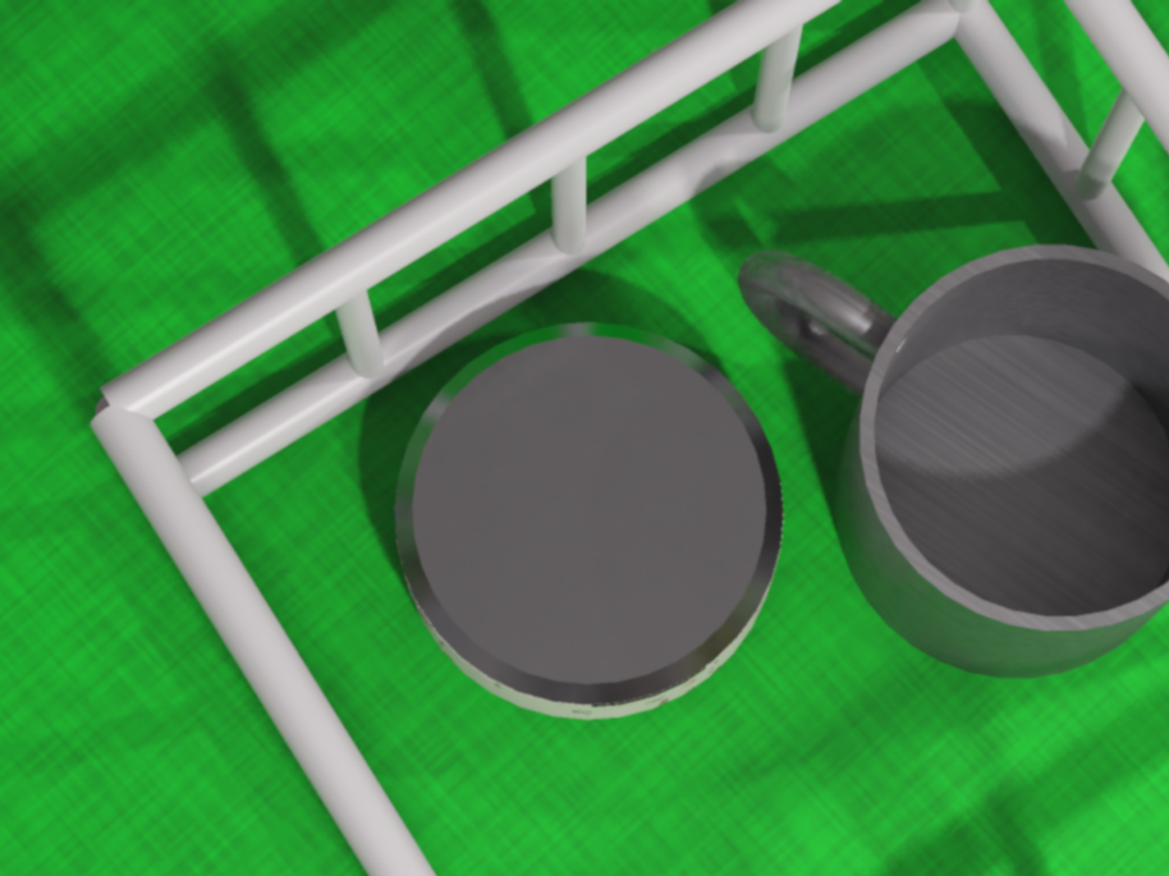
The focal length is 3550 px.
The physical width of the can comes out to 84 mm.
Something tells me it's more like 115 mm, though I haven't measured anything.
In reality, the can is 84 mm wide.
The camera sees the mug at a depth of 808 mm.
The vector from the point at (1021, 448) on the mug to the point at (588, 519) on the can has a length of 105 mm.
